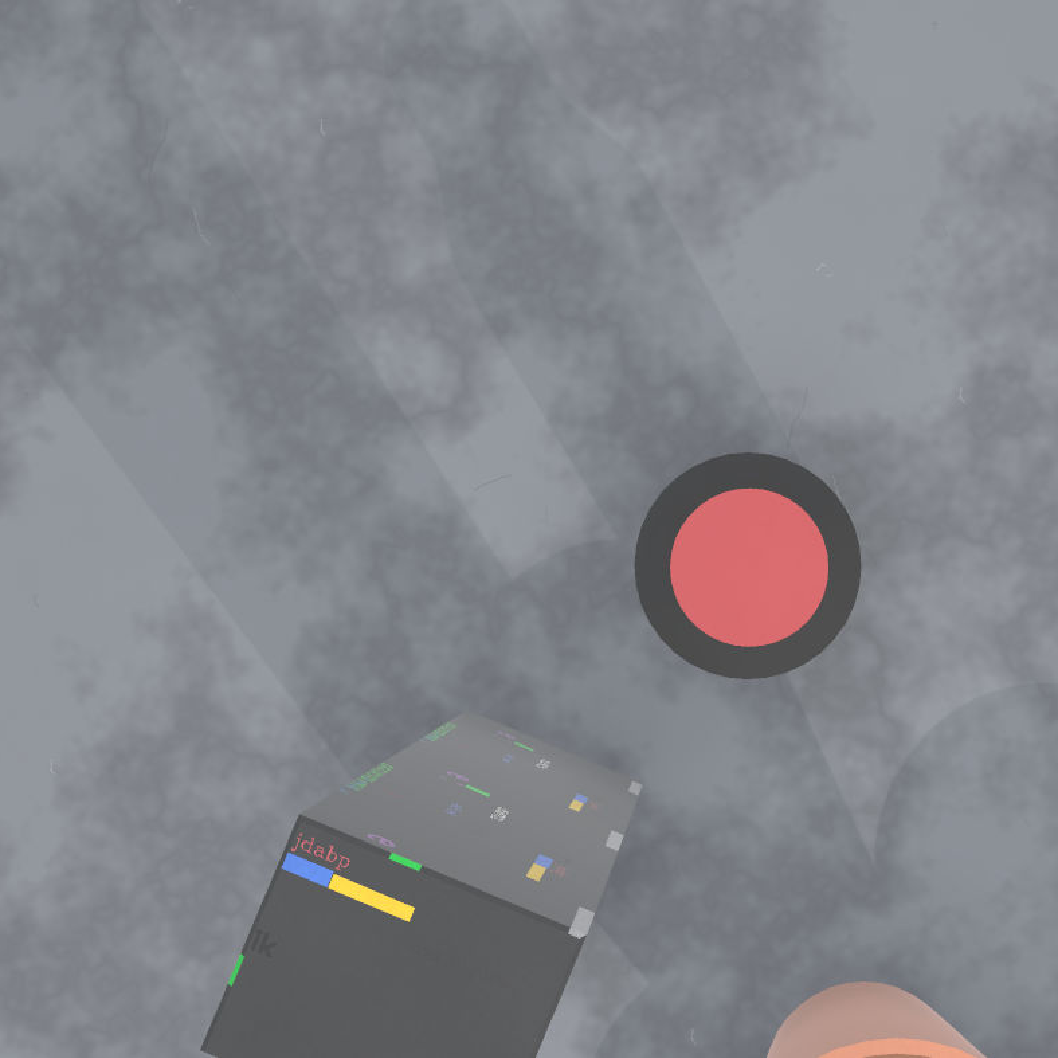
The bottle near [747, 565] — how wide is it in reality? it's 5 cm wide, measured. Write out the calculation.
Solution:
Physical span = 5.0 cm (your figure)
Answer: 5.0 cm
